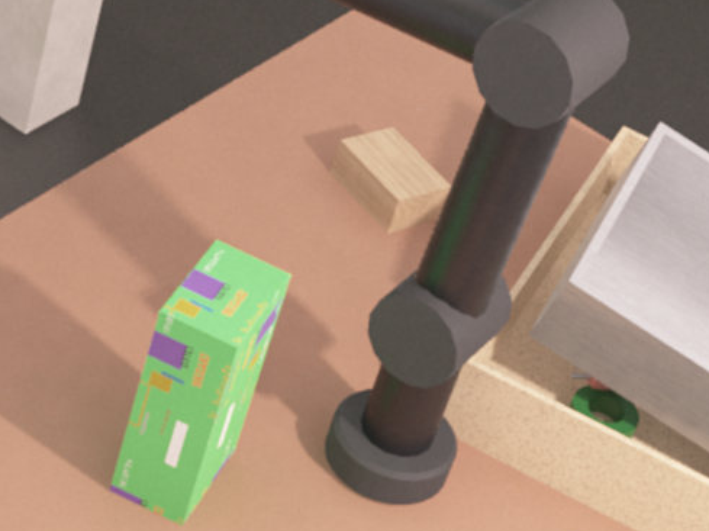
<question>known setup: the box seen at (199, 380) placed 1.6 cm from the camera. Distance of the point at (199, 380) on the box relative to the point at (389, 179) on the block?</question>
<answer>0.46 meters</answer>
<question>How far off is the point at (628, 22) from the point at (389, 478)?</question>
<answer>2.17 meters</answer>
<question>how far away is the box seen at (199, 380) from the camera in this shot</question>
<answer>1.6 cm can't be right. It looks like about 1.62 meters.</answer>
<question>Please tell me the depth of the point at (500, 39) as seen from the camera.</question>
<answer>1.53 meters</answer>
